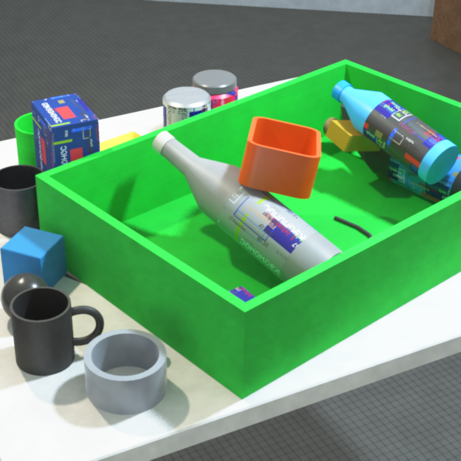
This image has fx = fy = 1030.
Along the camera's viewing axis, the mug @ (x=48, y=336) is 116.3 centimeters out.
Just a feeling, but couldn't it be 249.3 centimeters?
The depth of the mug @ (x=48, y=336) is 116.3 centimeters.
